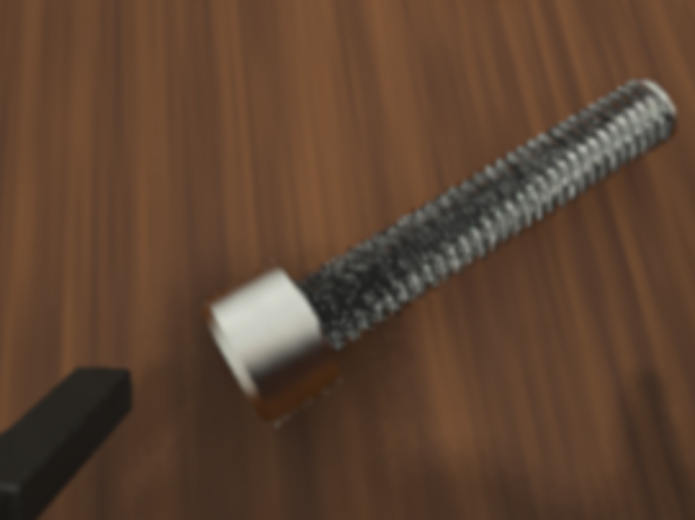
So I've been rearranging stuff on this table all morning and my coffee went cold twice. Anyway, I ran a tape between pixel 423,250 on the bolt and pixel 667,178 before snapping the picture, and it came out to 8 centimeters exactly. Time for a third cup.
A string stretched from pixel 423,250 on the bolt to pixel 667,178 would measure 8 centimeters.
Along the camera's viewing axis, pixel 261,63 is 22 centimeters out.
